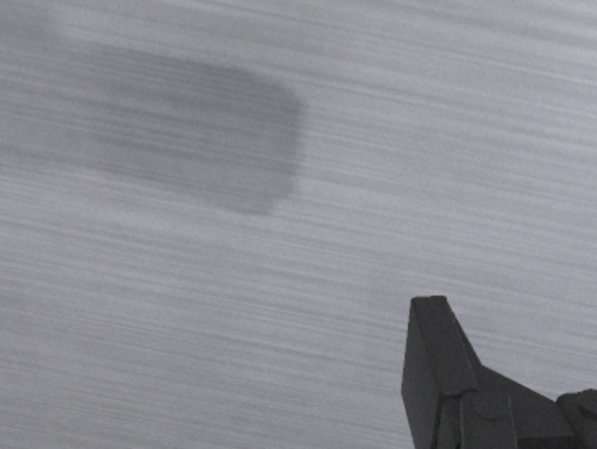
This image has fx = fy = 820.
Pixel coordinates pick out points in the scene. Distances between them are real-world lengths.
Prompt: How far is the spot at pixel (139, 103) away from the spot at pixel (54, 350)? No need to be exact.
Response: 0.09 m

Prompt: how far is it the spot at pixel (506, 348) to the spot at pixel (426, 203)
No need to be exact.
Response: 0.05 m

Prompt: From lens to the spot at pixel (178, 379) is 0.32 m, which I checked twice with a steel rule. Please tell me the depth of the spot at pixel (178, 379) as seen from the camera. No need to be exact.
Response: 0.32 m

